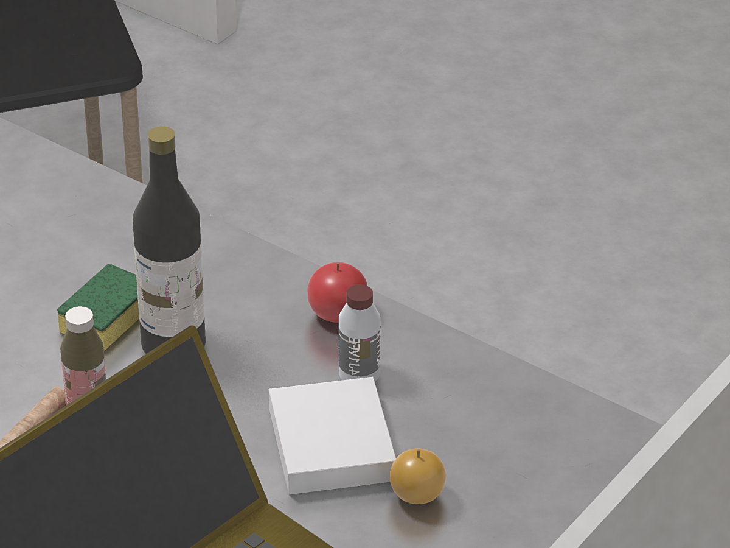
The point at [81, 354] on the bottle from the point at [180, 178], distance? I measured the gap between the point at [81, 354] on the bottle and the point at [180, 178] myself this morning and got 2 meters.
2 meters
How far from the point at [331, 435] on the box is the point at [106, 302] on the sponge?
0.35 meters
